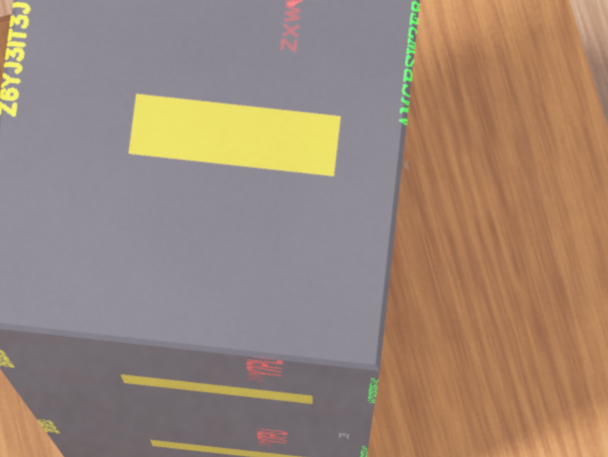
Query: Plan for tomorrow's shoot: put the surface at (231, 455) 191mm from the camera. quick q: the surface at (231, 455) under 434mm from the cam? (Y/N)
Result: N
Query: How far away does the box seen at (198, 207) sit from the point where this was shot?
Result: 443mm
